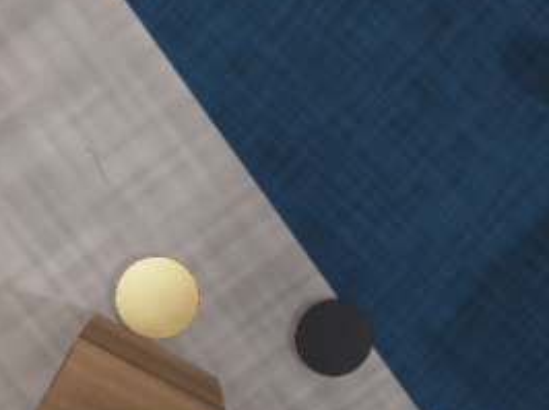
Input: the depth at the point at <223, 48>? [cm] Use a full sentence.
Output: Relative to the camera, the point at <223, 48> sits at a depth of 21.1 centimetres.
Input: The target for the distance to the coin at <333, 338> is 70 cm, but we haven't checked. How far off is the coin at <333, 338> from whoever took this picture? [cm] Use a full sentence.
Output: The depth of the coin at <333, 338> is 21.1 centimetres.
